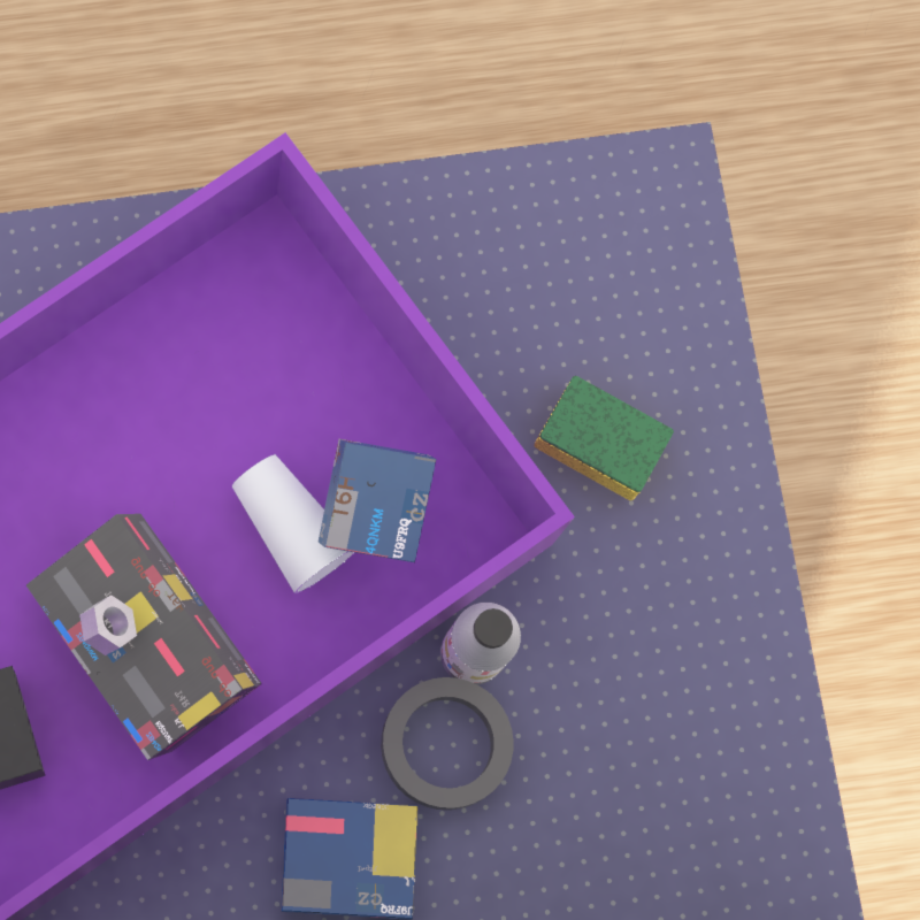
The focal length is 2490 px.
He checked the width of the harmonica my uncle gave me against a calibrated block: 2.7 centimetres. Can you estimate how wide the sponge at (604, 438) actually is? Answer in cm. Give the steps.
Depth ≈ 210.7 cm
Endpoints: (553, 410), (654, 466)
Apparent size = sqrt((654 - 553)^2 + (466 - 410)^2) = 115 px
Actual size = depth * apparent size / focal length = 210.7 * 115 / 2490 = 9.7 cm
